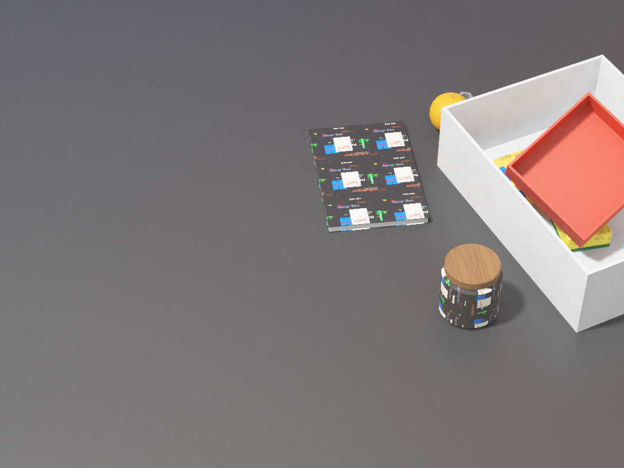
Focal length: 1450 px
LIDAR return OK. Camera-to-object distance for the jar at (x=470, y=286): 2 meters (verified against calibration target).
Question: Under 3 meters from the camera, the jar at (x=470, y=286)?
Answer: Yes

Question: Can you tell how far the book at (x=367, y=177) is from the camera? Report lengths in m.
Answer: 2.3 meters

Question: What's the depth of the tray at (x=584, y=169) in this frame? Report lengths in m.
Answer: 2.2 meters

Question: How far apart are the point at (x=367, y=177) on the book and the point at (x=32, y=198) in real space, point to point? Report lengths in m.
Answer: 0.5 meters

